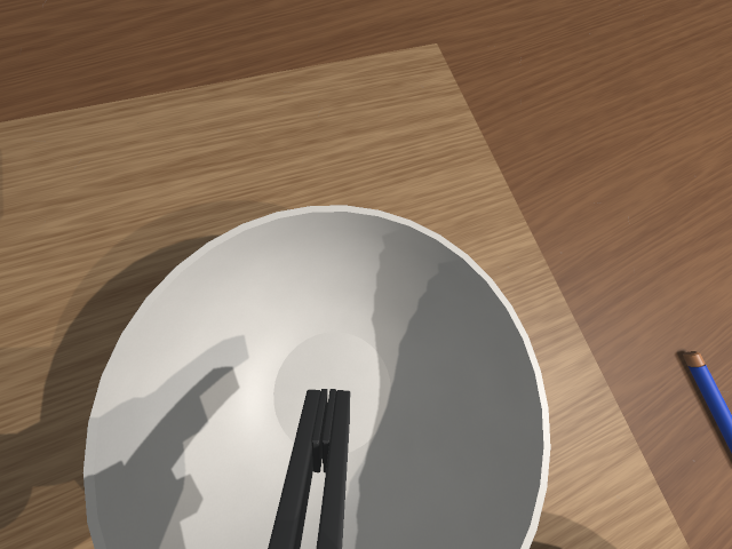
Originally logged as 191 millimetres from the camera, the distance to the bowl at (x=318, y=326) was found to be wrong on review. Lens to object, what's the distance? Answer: Depth: 187 millimetres.
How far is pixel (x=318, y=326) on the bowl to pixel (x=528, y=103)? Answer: Roughly 253 millimetres.
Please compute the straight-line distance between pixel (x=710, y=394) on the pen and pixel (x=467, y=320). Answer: roughly 203 millimetres
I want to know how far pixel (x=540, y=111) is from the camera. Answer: Estimated at 261 millimetres.
